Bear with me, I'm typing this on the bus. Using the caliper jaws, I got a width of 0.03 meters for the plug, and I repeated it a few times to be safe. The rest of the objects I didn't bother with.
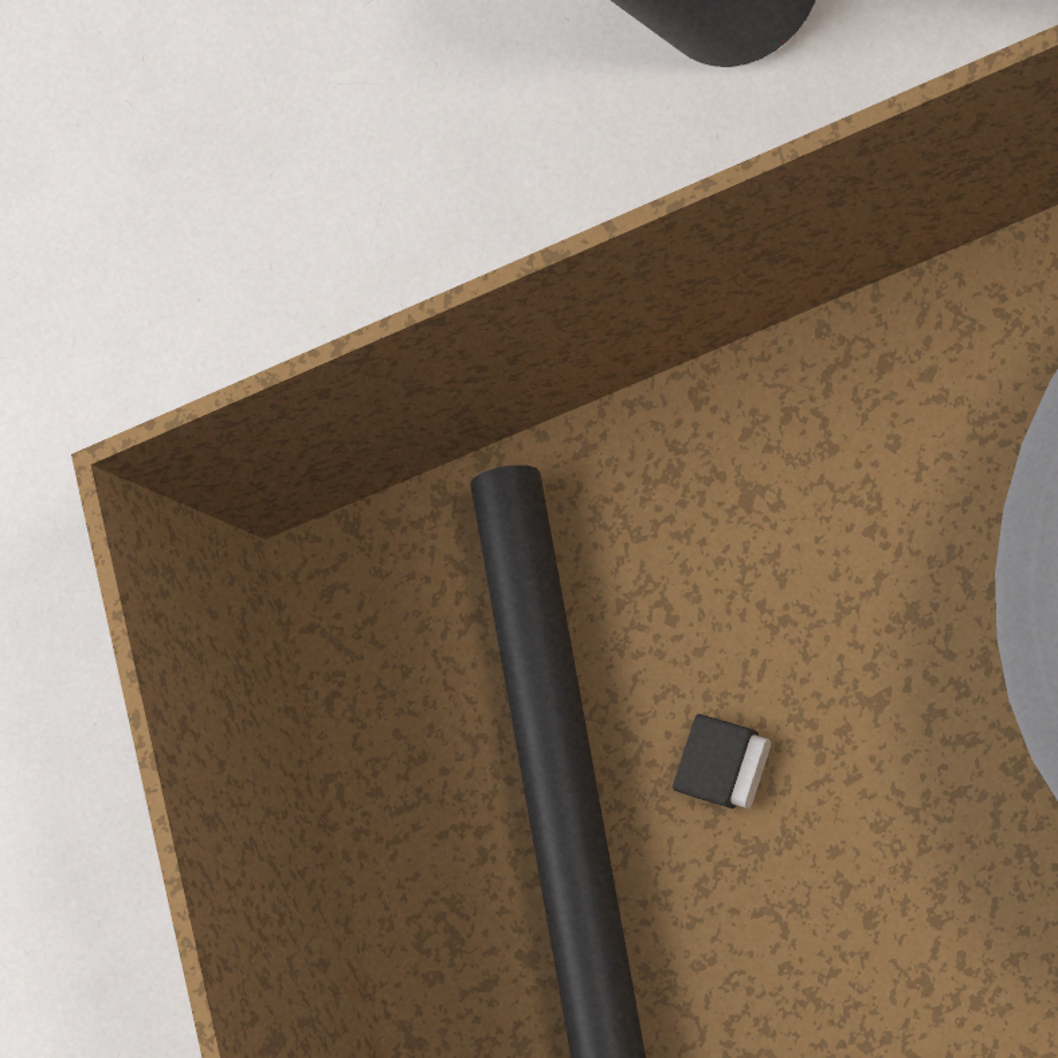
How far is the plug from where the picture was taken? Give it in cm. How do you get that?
Physical size = 3.0 cm (as stated)
Edge pixels: (683, 750), (760, 775)
Size in the image = sqrt((760 - 683)**2 + (775 - 750)**2) = 81 px
Focal length ~ 4640 px
Depth = focal length * physical size / size in the image = 4640 * 3.0 / 81 = 171.9 cm
